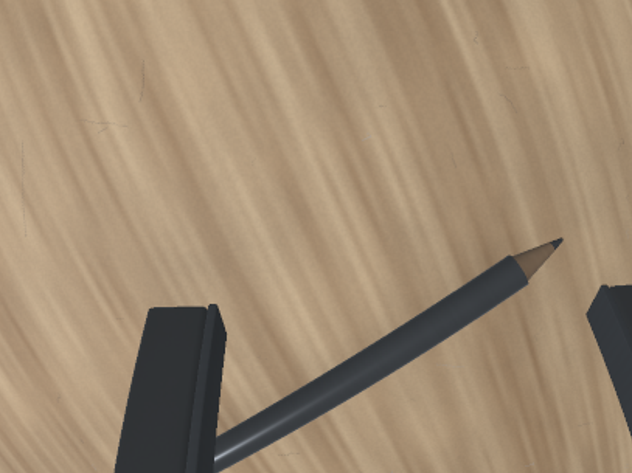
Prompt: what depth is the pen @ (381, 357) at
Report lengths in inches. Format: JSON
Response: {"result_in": 4.7}

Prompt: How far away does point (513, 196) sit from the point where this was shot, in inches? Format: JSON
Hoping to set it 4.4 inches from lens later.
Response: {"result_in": 4.8}

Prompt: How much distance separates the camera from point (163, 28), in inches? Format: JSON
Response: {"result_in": 4.3}

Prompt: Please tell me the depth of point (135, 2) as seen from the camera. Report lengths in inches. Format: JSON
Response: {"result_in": 4.2}

